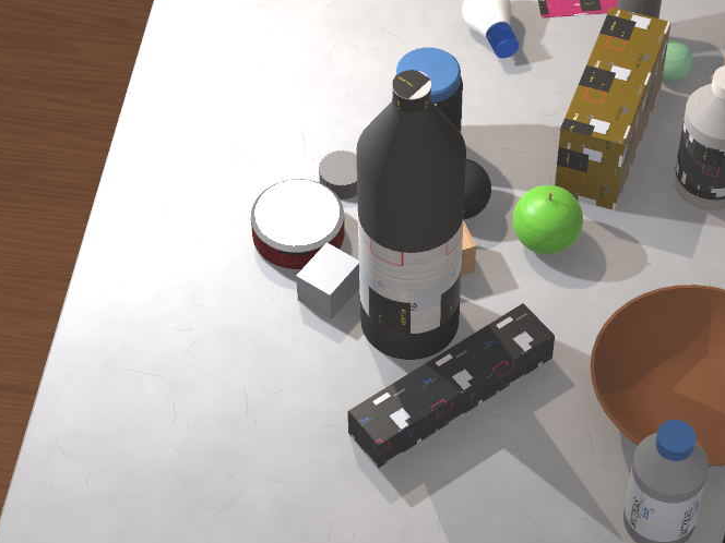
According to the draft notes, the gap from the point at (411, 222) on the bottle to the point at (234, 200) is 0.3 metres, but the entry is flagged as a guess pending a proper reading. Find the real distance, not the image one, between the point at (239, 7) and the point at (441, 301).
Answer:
0.47 metres
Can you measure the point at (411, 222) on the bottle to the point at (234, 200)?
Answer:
0.31 metres
